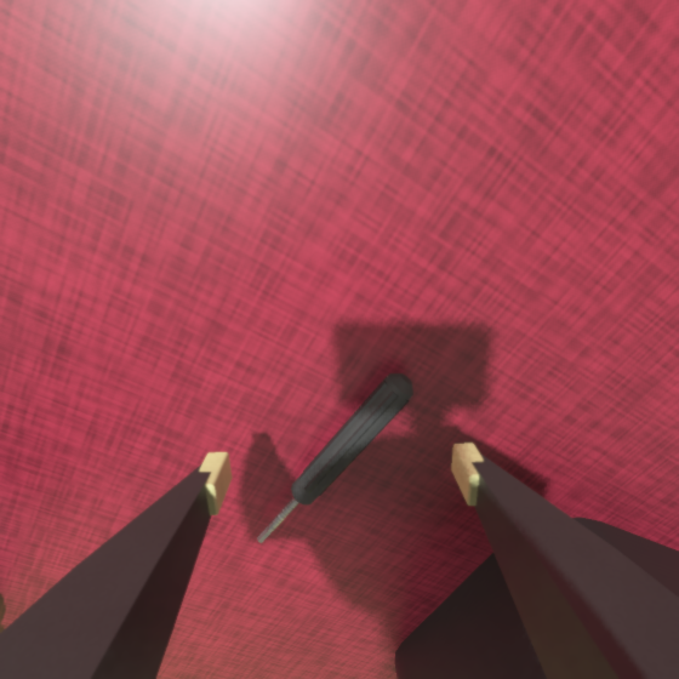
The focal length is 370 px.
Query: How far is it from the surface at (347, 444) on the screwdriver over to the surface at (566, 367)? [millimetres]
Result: 90
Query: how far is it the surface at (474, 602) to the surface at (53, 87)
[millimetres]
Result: 264
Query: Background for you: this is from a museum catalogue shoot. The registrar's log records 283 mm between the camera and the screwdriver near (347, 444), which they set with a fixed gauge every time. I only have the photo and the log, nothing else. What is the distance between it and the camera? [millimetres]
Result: 283
